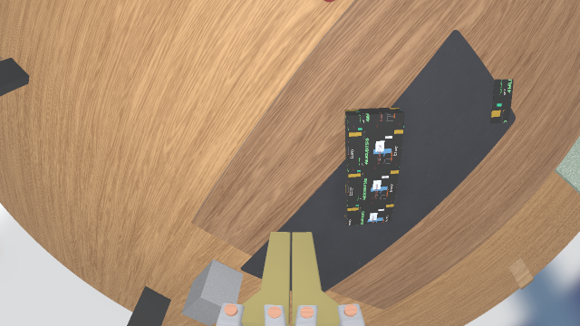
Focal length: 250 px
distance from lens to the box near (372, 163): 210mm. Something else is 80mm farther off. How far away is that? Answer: 290mm
